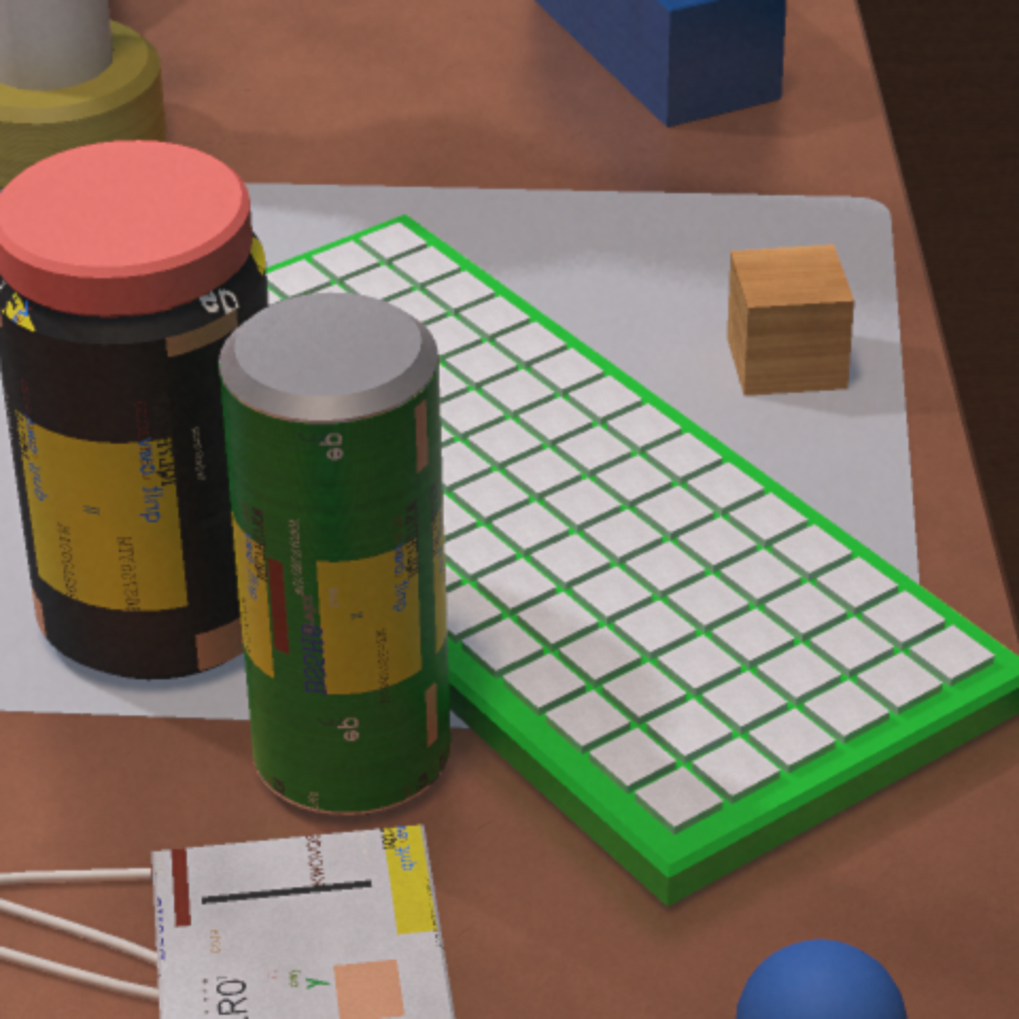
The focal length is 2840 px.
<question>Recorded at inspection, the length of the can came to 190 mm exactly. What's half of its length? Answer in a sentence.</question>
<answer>It works out to 95 mm.</answer>
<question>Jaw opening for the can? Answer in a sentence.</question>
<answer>The true width of the can is 71 mm.</answer>
